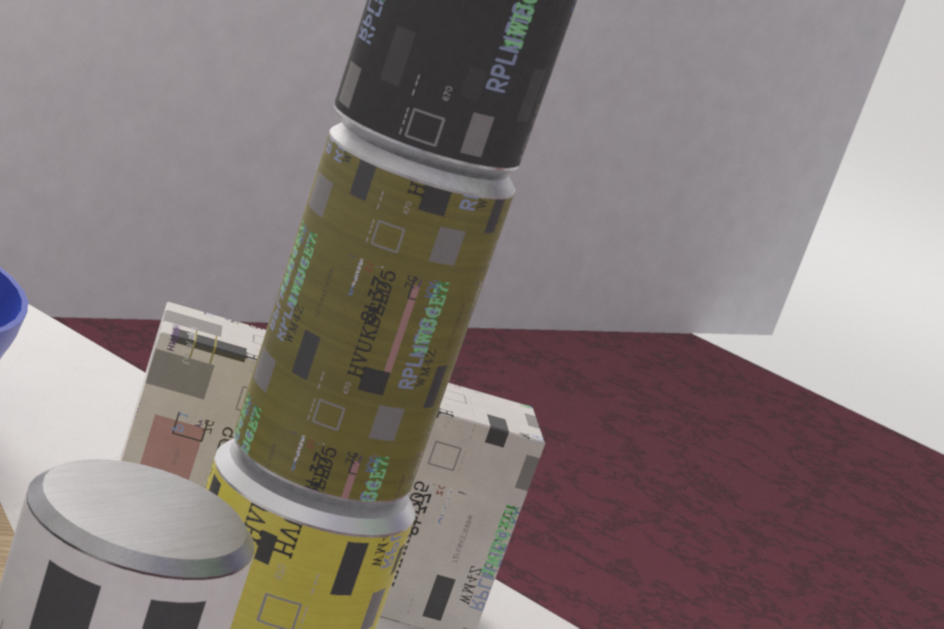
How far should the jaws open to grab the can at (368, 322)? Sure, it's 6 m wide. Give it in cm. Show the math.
6 m can't be right, so I'll go by the picture.
Distance ≈ 63.9 cm
Opposite edges: (278, 294), (458, 351)
Apparent size = √((458 - 278)² + (351 - 294)²) = 189 px
Focal length ≈ 1880 px
True size = distance · apparent size / focal length = 63.9 · 189 / 1880 = 6.4 cm
